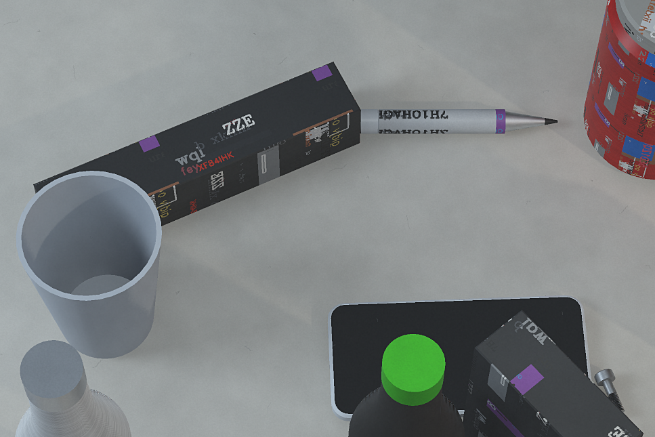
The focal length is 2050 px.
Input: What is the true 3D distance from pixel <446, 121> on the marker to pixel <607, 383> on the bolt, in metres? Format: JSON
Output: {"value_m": 0.197}
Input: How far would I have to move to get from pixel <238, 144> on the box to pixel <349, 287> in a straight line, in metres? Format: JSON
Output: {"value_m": 0.11}
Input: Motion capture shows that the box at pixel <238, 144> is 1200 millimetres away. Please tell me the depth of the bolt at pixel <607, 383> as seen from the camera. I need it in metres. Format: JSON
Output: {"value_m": 1.166}
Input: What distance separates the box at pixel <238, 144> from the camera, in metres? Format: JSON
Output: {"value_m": 1.2}
